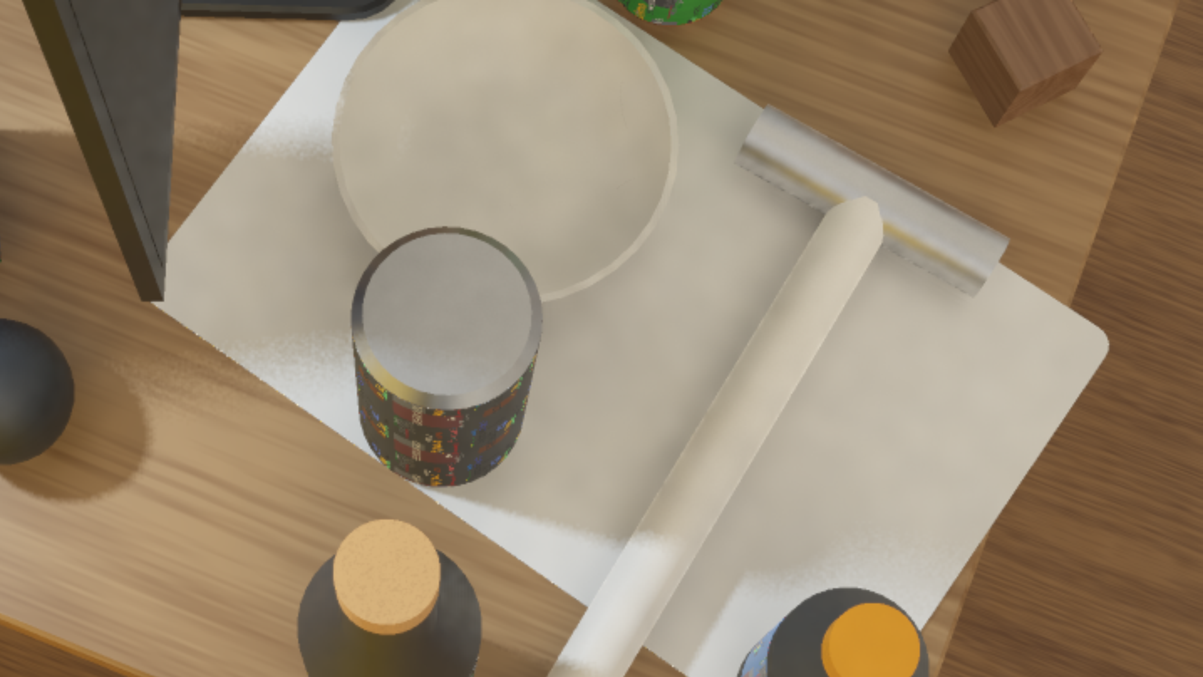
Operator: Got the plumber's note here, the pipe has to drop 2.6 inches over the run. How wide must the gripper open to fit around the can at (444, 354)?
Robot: Around 2.4 inches.
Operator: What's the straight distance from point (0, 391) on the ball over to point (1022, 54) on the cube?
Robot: Around 16.6 inches.
